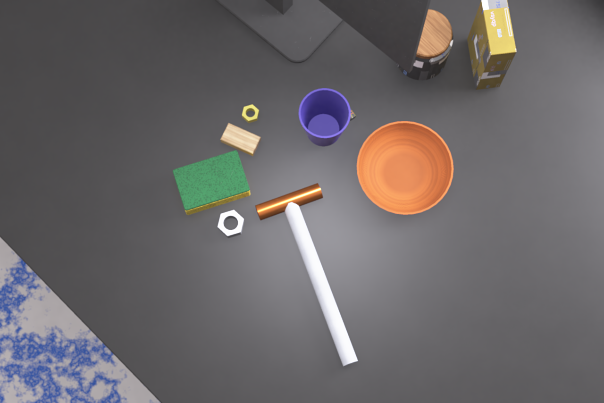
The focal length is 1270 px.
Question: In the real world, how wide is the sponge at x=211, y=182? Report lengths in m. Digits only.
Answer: 0.08

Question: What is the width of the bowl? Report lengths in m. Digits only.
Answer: 0.16

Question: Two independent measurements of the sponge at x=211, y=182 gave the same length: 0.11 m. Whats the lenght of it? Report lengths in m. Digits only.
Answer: 0.11

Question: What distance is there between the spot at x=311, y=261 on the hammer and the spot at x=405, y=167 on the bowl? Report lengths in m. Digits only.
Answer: 0.23

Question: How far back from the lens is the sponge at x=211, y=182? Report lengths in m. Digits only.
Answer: 2.06

